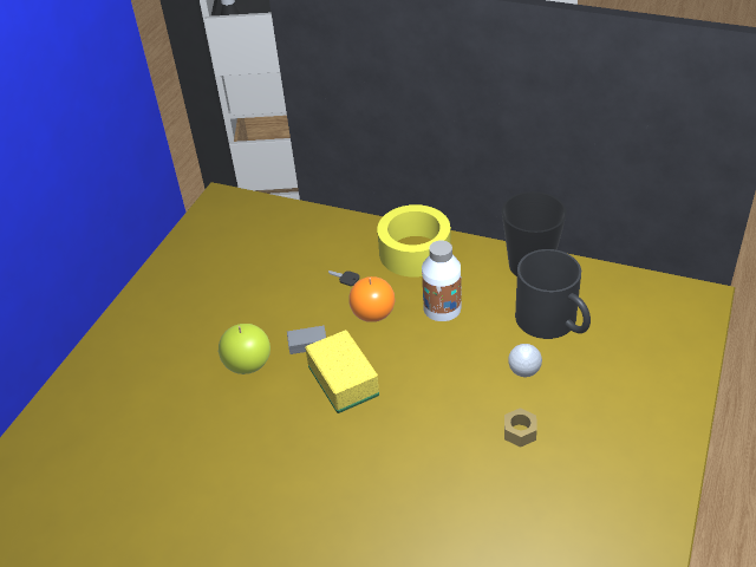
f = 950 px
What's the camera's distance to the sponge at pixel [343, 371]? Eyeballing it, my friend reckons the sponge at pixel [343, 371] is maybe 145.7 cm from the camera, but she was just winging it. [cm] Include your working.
Real size ~ 6.5 cm
Edges: (320, 384), (364, 357)
Size in the image = sqrt((364 - 320)**2 + (384 - 357)**2) = 52 px
Depth = focal length * real size / size in the image = 950 * 6.5 / 52 = 118.8 cm
